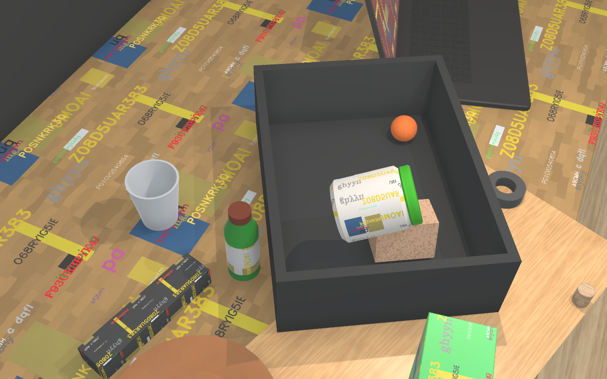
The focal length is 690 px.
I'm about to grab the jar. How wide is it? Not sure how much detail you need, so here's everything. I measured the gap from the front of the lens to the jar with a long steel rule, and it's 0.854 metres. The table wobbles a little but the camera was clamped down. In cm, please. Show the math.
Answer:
Depth = 85.4 cm (given)
Edge pixels: (334, 213), (416, 193)
Size in the image = sqrt((416 - 334)^2 + (213 - 193)^2) = 84 px
Real size = depth * size in the image / focal length = 85.4 * 84 / 690 = 10.4 cm
